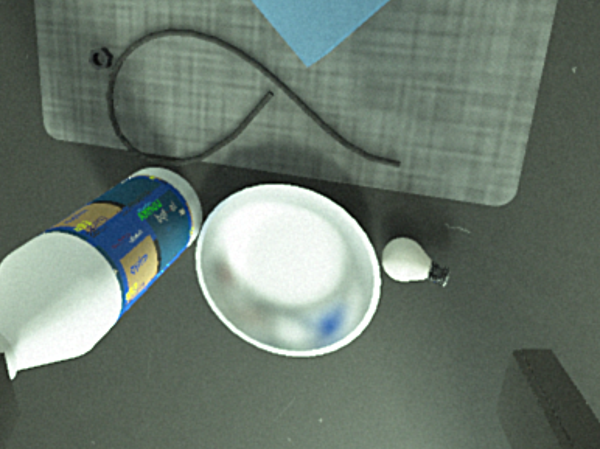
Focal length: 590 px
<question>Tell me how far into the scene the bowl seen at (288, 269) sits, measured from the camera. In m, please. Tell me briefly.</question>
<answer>That's 0.388 m.</answer>
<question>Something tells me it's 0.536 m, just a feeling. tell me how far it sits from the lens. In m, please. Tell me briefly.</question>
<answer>Approximately 0.388 m.</answer>
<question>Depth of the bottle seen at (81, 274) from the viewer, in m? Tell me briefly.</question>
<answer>Depth: 0.274 m.</answer>
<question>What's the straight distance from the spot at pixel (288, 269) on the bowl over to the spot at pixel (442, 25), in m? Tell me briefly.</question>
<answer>About 0.176 m apart.</answer>
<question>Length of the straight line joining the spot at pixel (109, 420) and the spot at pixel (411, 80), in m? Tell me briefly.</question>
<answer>Close to 0.363 m.</answer>
